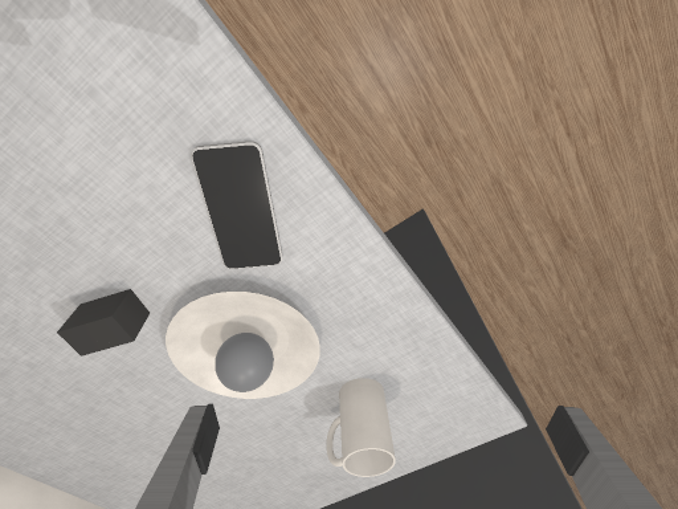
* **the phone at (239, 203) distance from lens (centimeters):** 40
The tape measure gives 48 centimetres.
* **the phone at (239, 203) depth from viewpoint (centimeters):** 48
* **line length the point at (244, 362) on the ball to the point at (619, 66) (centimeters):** 180
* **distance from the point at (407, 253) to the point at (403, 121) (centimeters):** 55
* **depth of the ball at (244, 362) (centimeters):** 54
